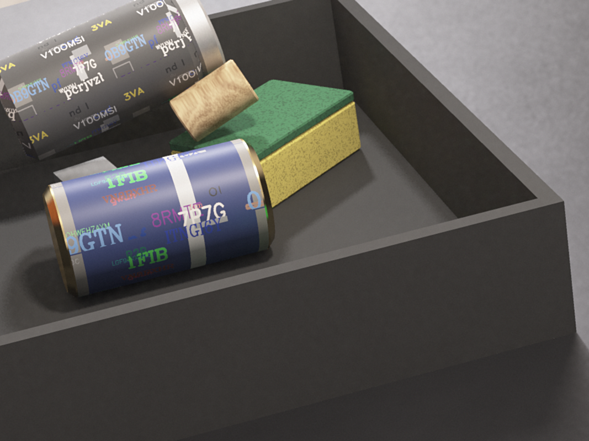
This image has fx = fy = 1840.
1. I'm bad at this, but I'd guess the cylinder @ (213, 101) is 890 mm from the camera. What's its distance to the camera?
About 1112 mm.
